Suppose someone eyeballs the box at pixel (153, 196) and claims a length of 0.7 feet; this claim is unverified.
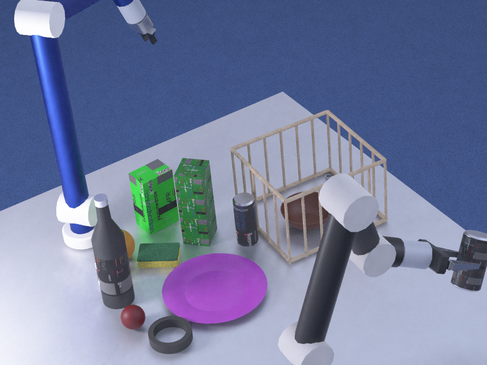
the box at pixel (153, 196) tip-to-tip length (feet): 0.6
